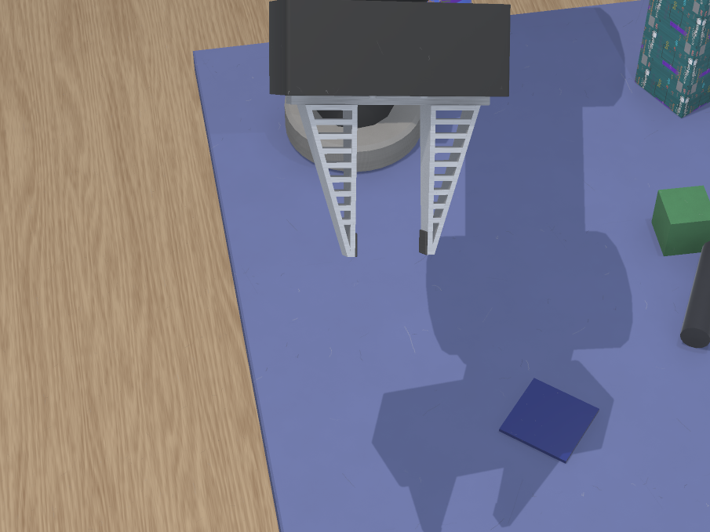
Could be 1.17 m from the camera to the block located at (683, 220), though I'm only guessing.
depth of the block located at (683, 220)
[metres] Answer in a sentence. The depth at the block located at (683, 220) is 1.43 m.
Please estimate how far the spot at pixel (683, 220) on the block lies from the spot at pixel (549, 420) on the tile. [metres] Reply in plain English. Straight-line distance, the spot at pixel (683, 220) on the block to the spot at pixel (549, 420) on the tile: 0.24 m.
